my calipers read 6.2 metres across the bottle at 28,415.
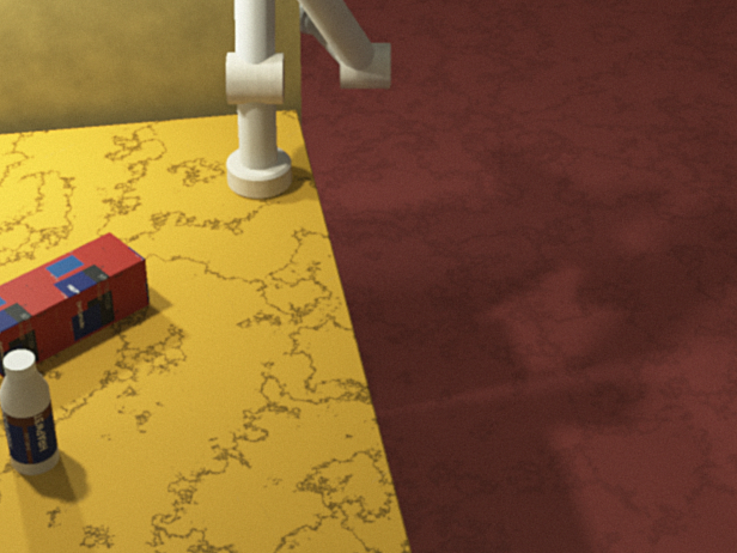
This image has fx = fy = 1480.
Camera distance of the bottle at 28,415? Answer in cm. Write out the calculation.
6.2 metres can't be right, so I'll go by the picture.
True size: about 4.9 cm
Edge pixels: (2, 416), (52, 408)
Size in the image = sqrt((52 - 2)^2 + (416 - 408)^2) = 51 px
Depth = focal length * true size / size in the image = 1480 * 4.9 / 51 = 142.2 cm
